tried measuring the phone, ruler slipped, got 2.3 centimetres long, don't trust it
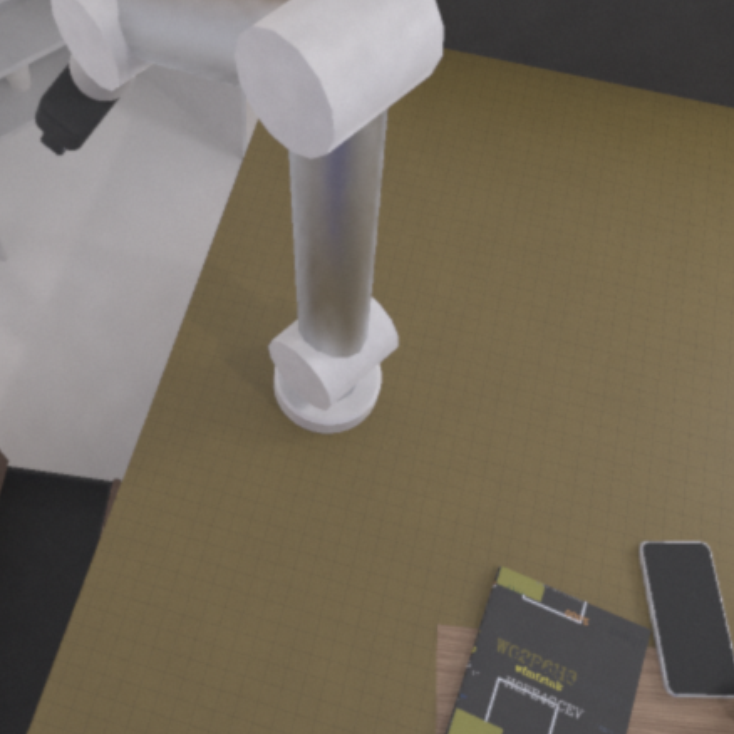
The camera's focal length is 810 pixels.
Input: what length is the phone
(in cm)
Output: Around 15.3 cm.
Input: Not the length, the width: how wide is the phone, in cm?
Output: Around 7.8 cm.
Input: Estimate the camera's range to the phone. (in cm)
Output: Around 83.3 cm.
